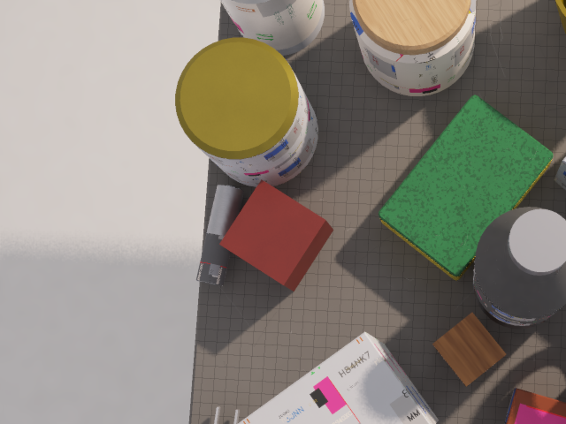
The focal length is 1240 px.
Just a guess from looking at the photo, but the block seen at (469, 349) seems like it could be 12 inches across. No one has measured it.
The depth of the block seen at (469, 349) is 30 inches.
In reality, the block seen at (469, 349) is 1.2 inches wide.
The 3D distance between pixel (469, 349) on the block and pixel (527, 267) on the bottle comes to 7.4 inches.
